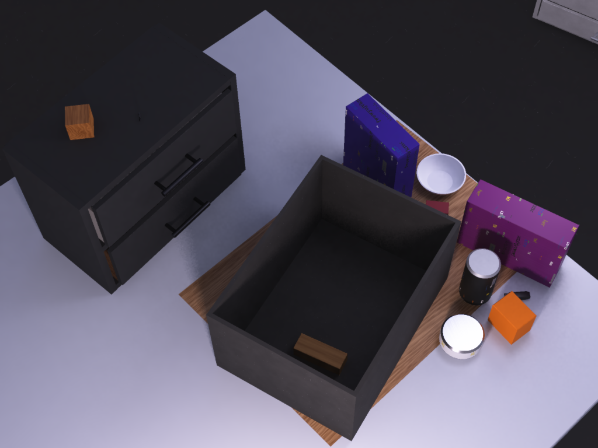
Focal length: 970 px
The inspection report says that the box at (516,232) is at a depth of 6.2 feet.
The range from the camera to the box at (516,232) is 6.2 feet.
